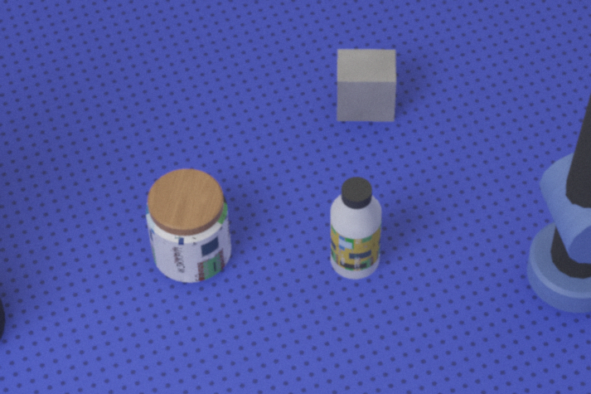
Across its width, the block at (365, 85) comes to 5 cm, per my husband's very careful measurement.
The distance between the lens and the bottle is 125 cm.
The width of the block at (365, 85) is 5 cm.
